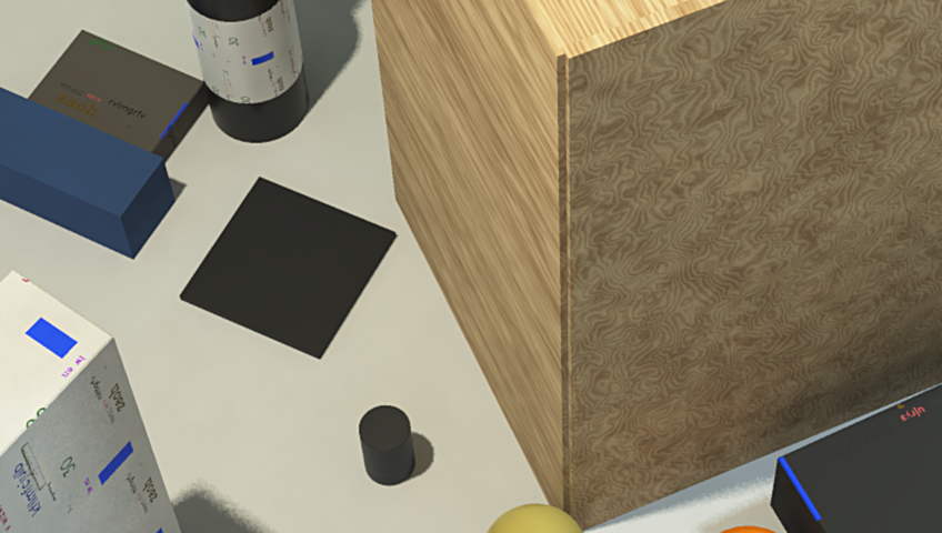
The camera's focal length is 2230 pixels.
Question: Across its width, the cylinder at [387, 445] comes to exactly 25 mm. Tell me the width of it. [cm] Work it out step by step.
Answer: Real span ~ 2.5 cm (as stated)
So the width is 2.5 cm.
